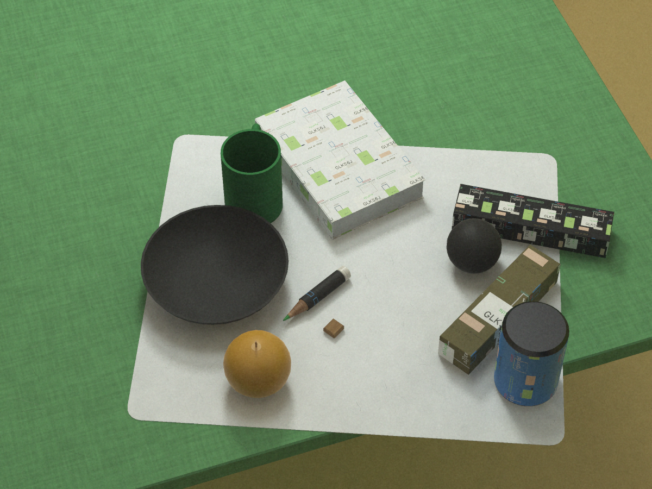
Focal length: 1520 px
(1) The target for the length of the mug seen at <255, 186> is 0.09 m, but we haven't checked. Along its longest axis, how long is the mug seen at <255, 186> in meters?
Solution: 0.1
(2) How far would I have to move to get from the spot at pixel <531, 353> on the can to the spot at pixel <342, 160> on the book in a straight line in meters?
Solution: 0.4
